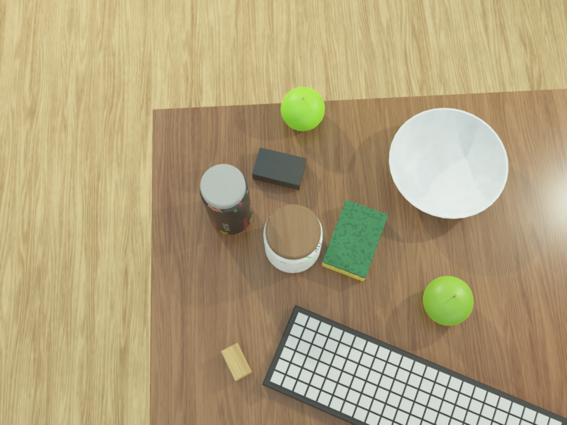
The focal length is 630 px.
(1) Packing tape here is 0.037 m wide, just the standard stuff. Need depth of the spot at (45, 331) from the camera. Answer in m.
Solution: 1.696 m
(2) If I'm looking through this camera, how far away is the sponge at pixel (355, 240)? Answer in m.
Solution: 0.994 m
